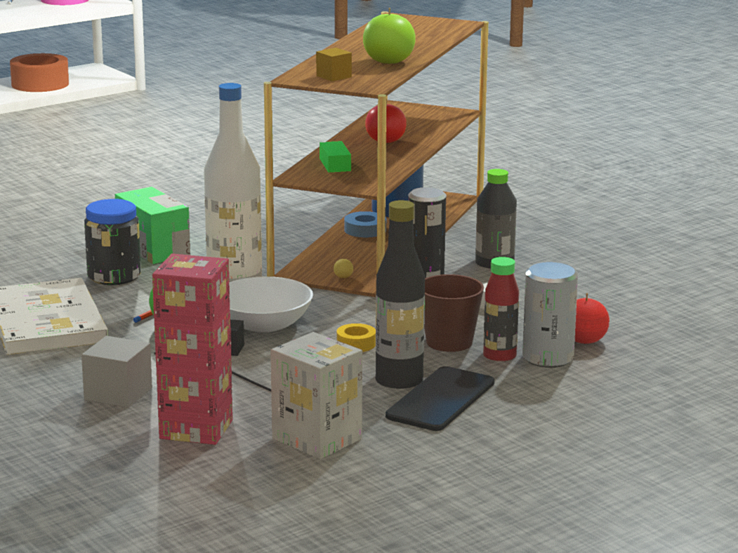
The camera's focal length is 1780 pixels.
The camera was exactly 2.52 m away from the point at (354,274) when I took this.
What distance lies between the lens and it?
2.52 m
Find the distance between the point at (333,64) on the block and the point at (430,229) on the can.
0.26 m
